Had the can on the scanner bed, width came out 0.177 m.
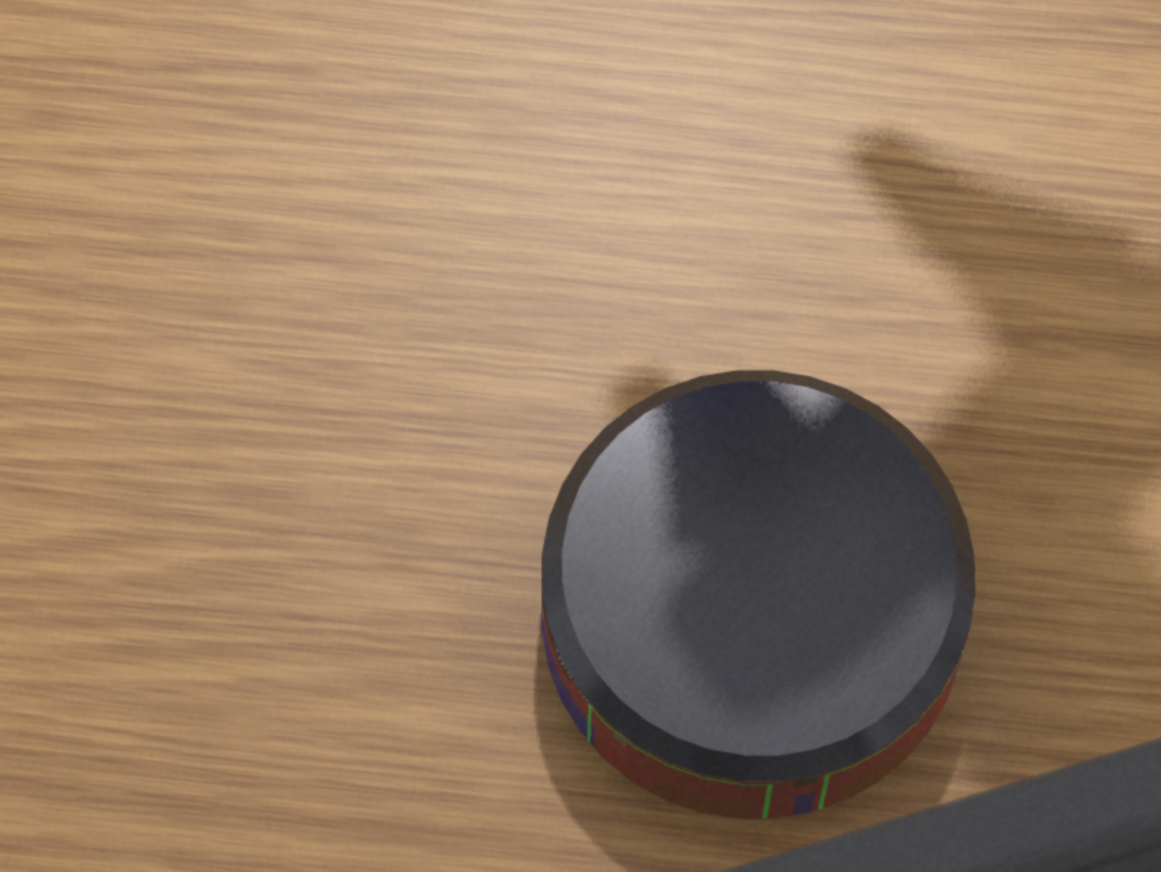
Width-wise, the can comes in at 0.177 m.
